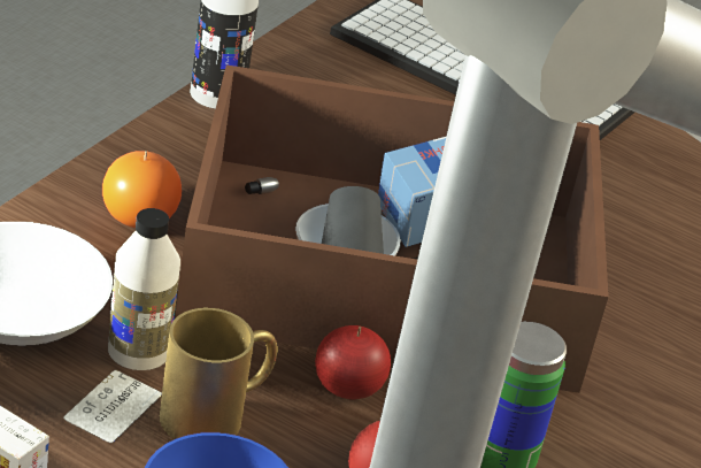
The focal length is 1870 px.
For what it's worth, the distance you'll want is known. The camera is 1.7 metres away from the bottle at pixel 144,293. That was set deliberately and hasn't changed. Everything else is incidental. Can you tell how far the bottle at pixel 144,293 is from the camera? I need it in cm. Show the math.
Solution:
Depth = 170.0 cm (your figure)
So the depth is 170.0 cm.
